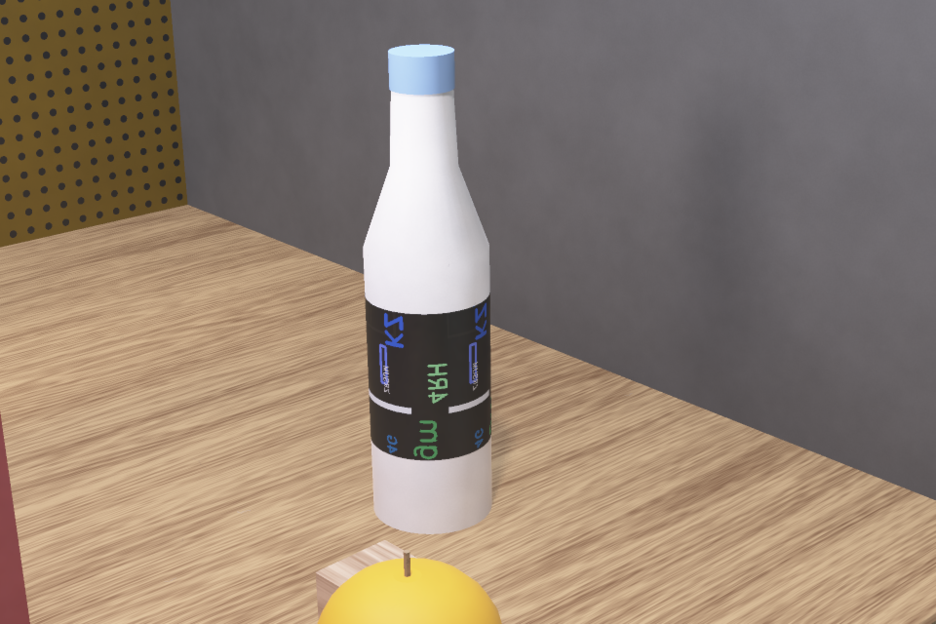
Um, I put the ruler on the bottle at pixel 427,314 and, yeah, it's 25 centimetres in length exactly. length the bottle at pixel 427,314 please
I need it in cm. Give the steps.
Actual size: about 25.0 cm (from the question)
There's nothing to calculate: the length is 25.0 cm.
